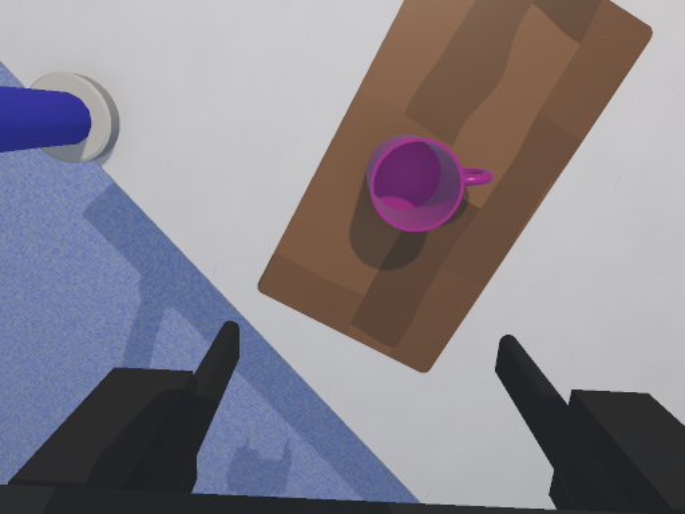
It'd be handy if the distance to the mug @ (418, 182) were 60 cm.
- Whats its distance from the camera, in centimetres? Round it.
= 51
